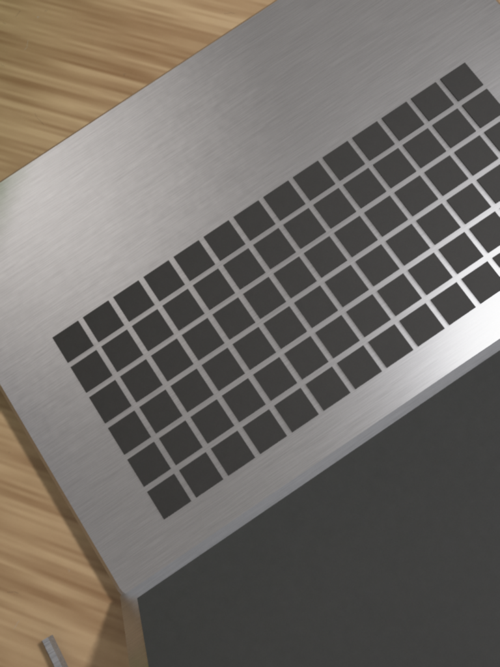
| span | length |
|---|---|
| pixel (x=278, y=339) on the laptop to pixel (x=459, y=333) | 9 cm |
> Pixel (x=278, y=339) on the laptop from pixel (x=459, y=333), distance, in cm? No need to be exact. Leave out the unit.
9
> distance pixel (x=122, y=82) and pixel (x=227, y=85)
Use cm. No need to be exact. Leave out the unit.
7
